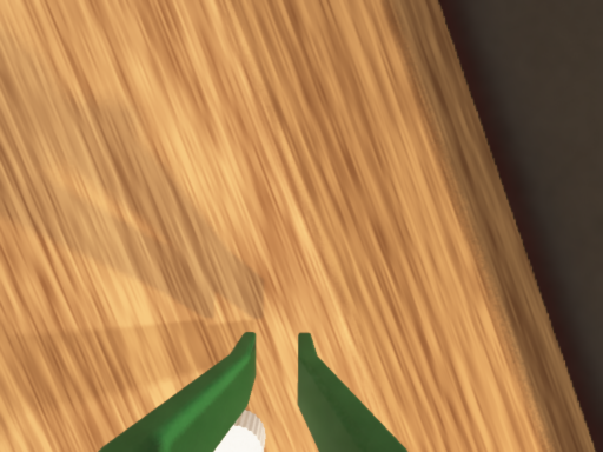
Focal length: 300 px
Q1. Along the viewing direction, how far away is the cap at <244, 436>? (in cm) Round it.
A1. It's about 17 centimeters away.

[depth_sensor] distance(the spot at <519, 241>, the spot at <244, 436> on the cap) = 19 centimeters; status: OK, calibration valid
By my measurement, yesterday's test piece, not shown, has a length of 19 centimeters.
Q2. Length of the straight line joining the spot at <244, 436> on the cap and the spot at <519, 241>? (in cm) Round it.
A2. According to the information above, 19 centimeters.

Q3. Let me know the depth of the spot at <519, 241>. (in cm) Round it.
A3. The camera is 18 centimeters from the spot at <519, 241>.

